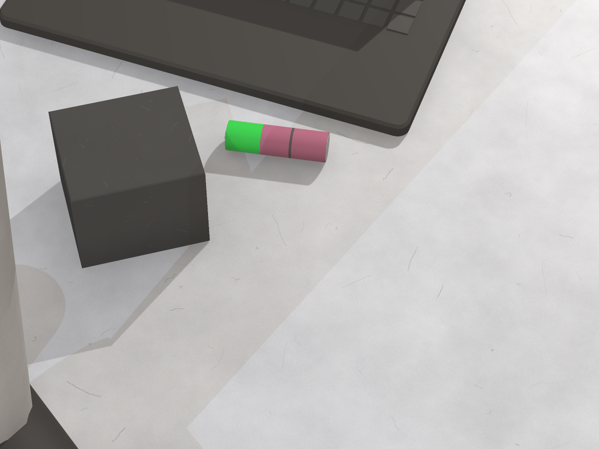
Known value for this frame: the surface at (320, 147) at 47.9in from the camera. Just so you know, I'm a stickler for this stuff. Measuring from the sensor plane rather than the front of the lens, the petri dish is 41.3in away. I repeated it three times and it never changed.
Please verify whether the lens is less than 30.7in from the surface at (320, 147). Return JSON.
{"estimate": false}
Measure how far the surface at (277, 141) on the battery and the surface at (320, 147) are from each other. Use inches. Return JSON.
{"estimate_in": 1.3}
